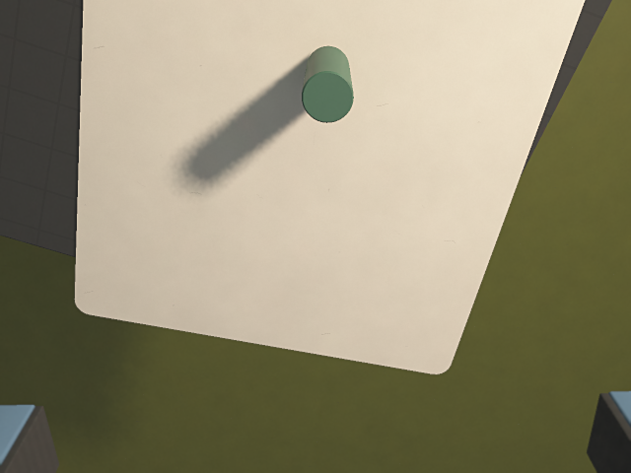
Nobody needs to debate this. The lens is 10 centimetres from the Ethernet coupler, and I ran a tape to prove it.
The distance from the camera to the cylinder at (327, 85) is 34 centimetres.
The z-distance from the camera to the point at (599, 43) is 119 centimetres.
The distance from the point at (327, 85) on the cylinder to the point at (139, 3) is 15 centimetres.
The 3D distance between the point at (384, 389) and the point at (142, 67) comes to 129 centimetres.
